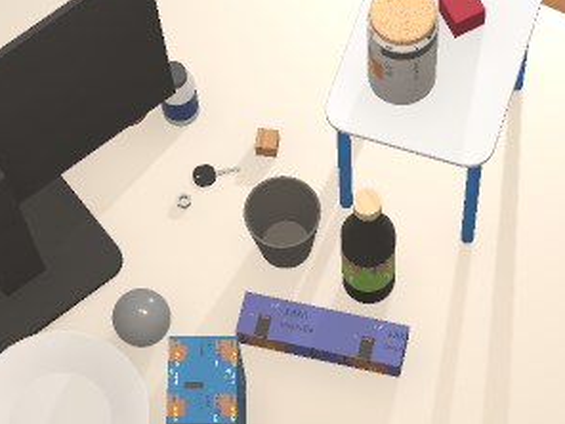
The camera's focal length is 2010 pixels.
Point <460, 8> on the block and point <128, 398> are 0.57 m apart.
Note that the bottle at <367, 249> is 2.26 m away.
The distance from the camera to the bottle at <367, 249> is 2.26 m.
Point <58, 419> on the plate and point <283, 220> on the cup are 0.36 m apart.
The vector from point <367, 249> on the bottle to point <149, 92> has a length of 0.31 m.
